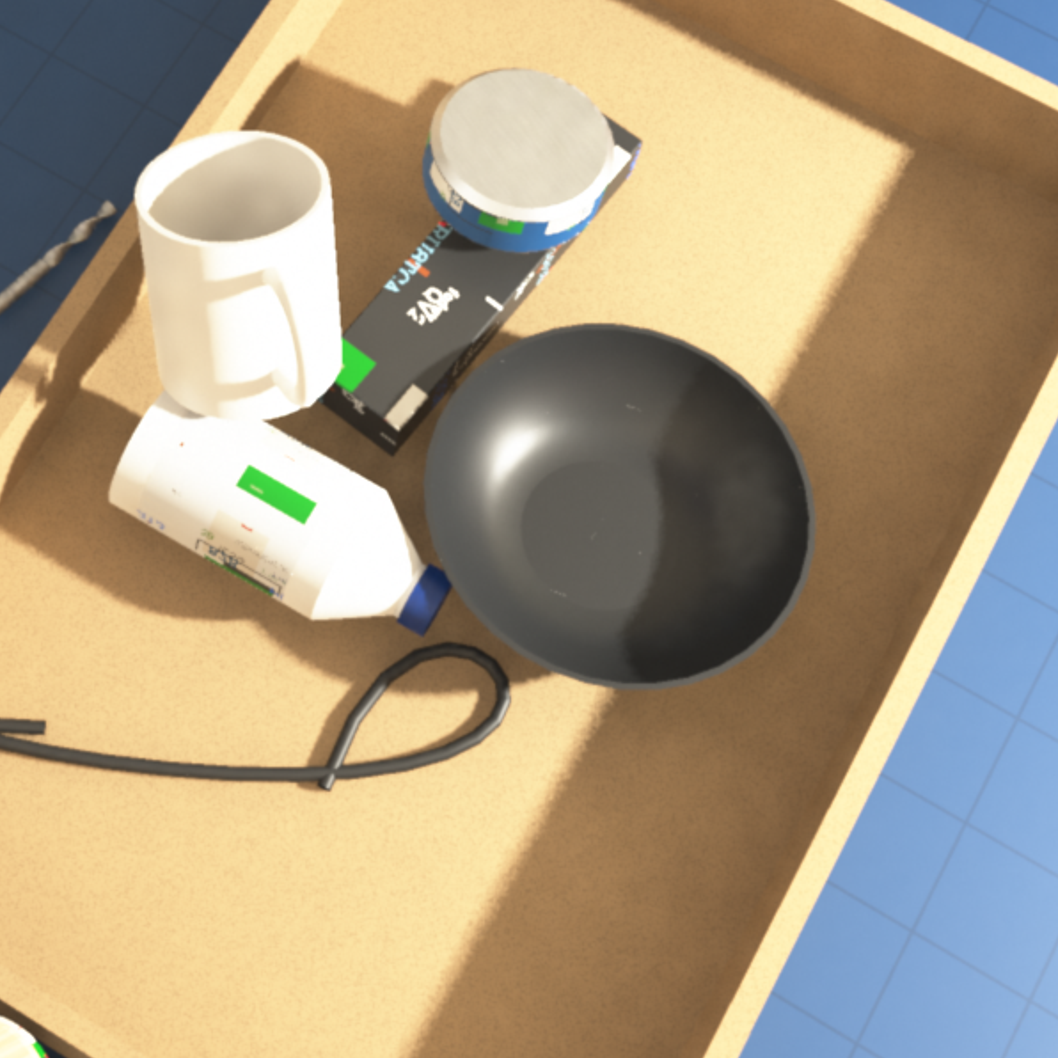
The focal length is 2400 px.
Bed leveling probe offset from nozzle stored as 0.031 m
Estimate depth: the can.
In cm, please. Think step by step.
Physical size ≈ 8.3 cm
Opposite edges: (428, 138), (605, 182)
Size in the image = √((605 − 428)² + (182 − 138)²) = 182 px
Distance from the camera = focal length × physical size / size in the image = 2400 × 8.3 / 182 = 109.5 cm
